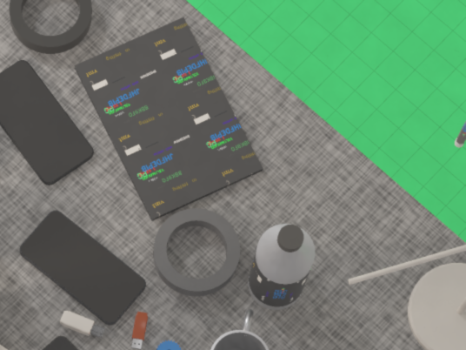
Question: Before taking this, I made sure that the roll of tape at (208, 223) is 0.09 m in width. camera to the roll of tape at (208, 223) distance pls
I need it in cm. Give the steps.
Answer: Real size ≈ 9.0 cm, as given
Edge pixels: (153, 252), (239, 252)
Size in pixels = 239 - 153 = 86 px
Focal length ≈ 2080 px
Distance = focal length · real size / size in pixels = 2080 · 9.0 / 86 = 217.7 cm
